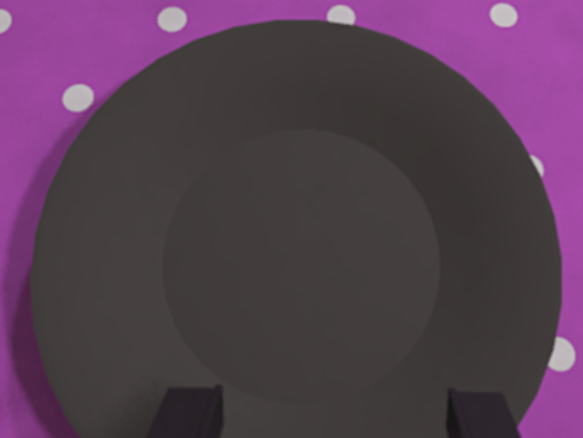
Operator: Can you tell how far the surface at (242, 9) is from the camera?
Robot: 265 millimetres
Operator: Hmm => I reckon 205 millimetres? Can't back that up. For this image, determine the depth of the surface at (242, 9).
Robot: 265 millimetres
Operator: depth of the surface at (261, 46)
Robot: 239 millimetres
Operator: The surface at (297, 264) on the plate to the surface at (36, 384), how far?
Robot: 100 millimetres
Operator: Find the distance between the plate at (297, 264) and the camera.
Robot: 231 millimetres
